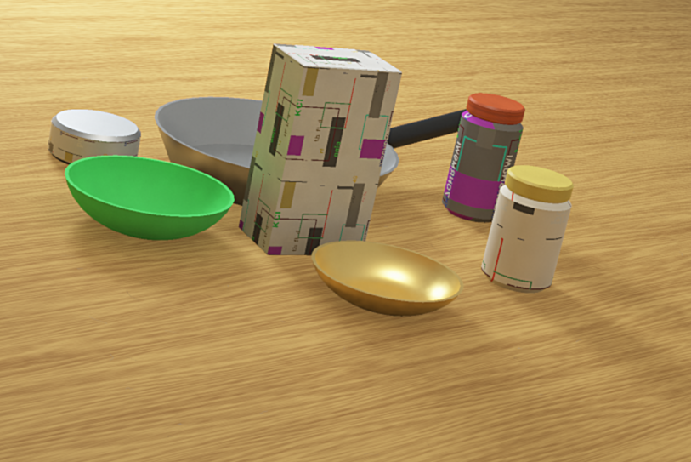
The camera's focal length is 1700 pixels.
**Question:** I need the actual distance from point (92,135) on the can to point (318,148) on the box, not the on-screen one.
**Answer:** 0.24 m

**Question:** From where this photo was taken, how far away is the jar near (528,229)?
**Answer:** 1.47 m

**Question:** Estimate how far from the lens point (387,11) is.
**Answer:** 2.53 m

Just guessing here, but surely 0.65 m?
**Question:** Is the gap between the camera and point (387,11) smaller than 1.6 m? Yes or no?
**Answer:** no

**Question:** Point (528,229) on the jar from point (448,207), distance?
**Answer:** 0.2 m

